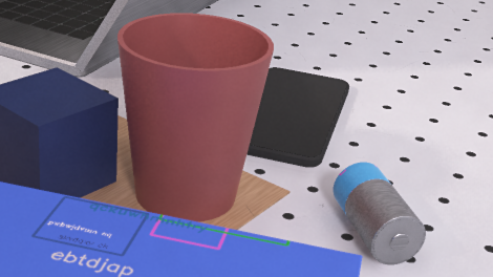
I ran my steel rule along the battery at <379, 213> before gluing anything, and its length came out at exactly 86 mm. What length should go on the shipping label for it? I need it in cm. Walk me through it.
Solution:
True span ≈ 8.6 cm (given)
There's nothing to calculate: the length is 8.6 cm.
